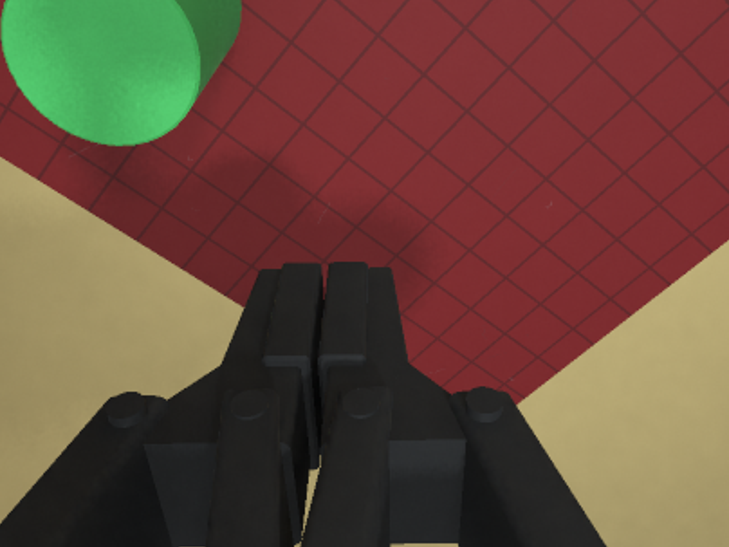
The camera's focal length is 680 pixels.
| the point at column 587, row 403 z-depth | 30 centimetres |
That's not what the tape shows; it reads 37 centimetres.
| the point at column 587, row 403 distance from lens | 37 centimetres |
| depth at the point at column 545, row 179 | 29.2 centimetres |
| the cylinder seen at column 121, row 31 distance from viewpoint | 18.9 centimetres |
